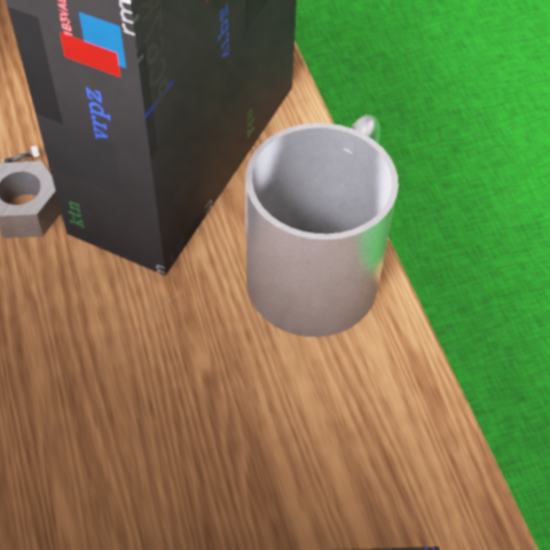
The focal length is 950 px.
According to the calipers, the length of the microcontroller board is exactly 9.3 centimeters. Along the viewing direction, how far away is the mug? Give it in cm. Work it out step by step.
Physical size ~ 10.9 cm
Edges: (320, 124), (323, 336)
Size in pixels = sqrt((323 - 320)**2 + (336 - 124)**2) = 212 px
Depth = focal length * physical size / size in pixels = 950 * 10.9 / 212 = 48.8 cm
